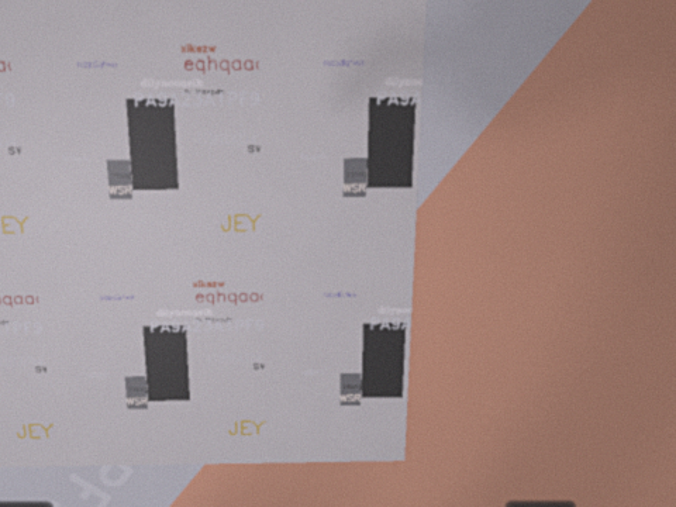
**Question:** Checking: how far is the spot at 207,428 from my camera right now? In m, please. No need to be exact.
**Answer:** Around 0.29 m.

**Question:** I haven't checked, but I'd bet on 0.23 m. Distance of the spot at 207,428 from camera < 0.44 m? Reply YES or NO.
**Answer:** YES.

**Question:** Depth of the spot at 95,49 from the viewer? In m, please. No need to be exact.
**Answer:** Around 0.25 m.

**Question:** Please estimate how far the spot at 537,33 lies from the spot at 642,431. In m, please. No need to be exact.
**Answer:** Around 0.19 m.

